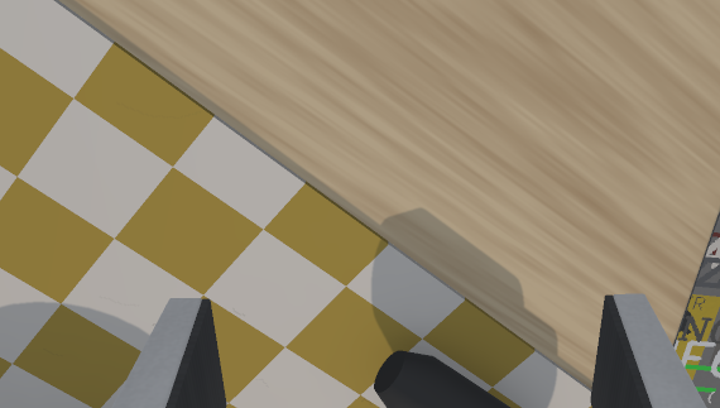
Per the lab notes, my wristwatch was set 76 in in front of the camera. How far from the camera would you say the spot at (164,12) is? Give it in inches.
6.1 in.
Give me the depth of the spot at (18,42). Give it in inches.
6.2 in.
